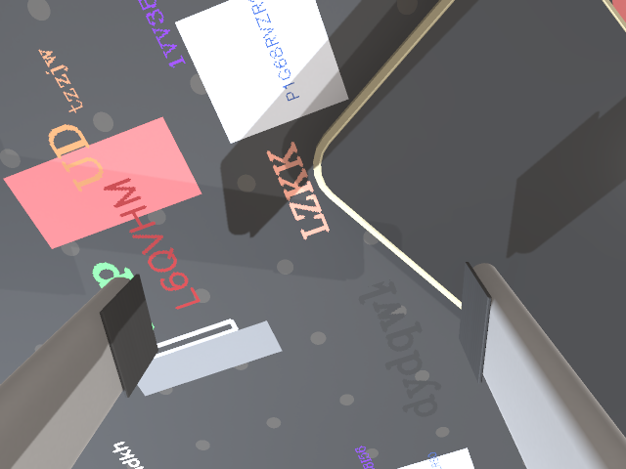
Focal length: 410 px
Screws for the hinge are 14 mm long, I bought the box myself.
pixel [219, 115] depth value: 107 mm
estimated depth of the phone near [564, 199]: 103 mm
